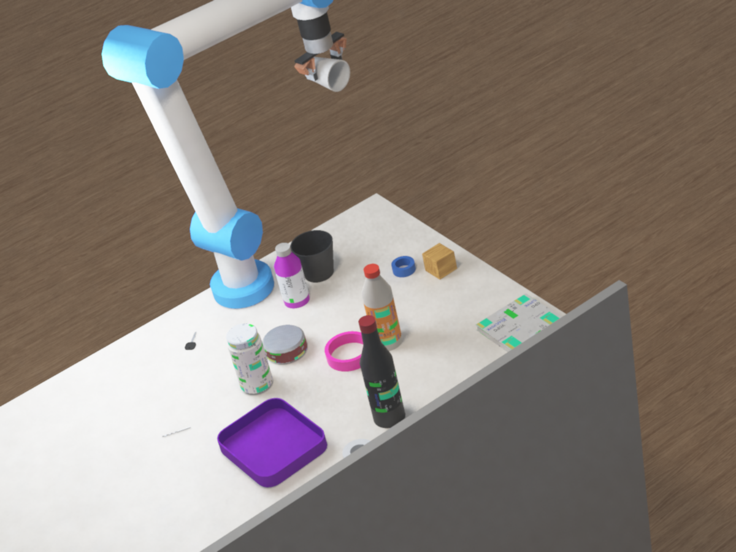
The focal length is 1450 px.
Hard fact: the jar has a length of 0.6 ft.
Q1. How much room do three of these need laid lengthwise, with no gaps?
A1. That comes to 1.8 ft.

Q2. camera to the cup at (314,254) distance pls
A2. That's 12.8 ft.

